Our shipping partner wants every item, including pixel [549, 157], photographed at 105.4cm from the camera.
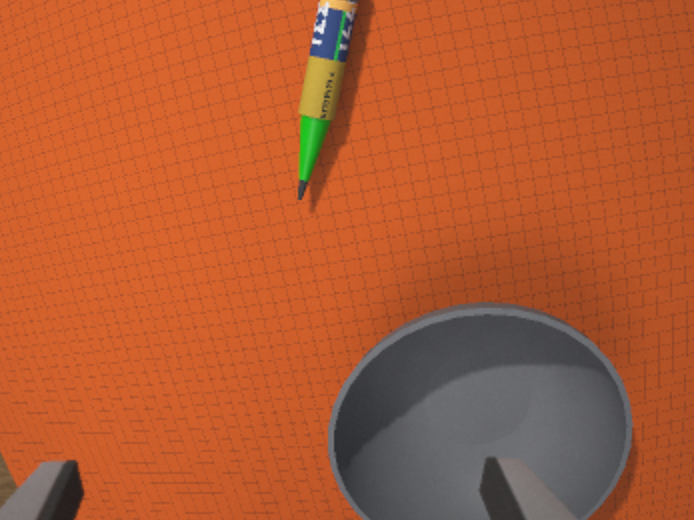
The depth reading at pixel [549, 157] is 28.1cm.
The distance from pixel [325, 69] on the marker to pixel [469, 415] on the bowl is 19.3cm.
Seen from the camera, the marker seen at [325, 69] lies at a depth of 26.7cm.
